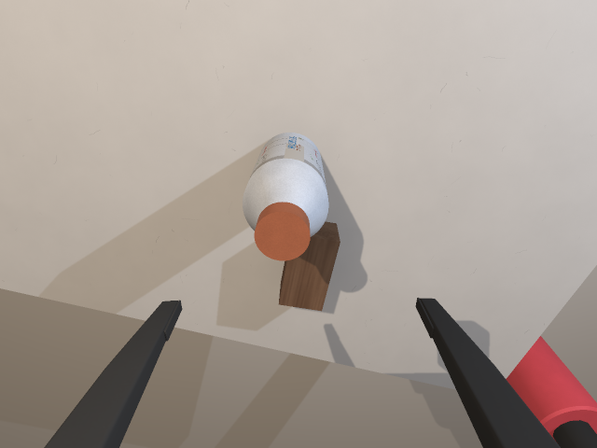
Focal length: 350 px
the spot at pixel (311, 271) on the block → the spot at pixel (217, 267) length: 4.1 inches
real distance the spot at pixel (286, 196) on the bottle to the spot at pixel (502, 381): 5.2 inches
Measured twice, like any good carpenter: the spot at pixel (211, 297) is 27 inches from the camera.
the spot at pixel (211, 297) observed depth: 27 inches
